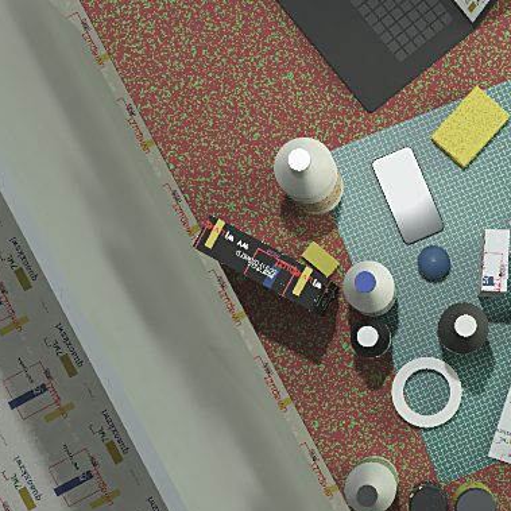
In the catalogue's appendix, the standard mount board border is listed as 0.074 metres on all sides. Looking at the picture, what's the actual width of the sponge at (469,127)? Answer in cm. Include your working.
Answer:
Depth ≈ 228.6 cm
Edges: (453, 112), (486, 142)
Span in pixels = sqrt((486 - 453)^2 + (142 - 112)^2) = 45 px
Focal length ≈ 1430 px
Physical span = depth * span in pixels / focal length = 228.6 * 45 / 1430 = 7.2 cm
